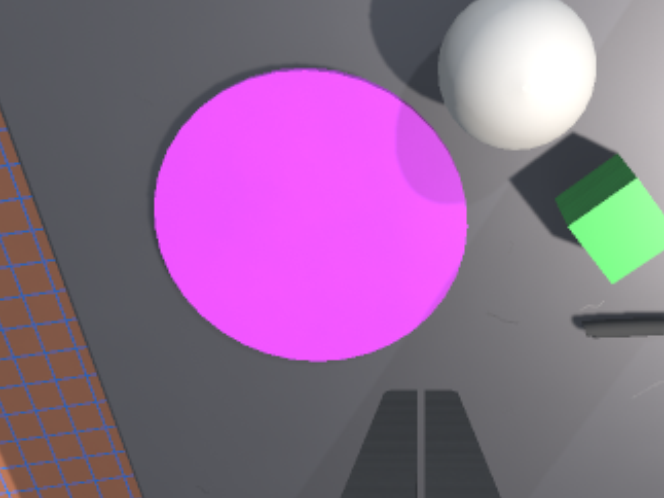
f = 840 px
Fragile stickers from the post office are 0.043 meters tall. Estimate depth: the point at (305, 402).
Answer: About 0.298 meters
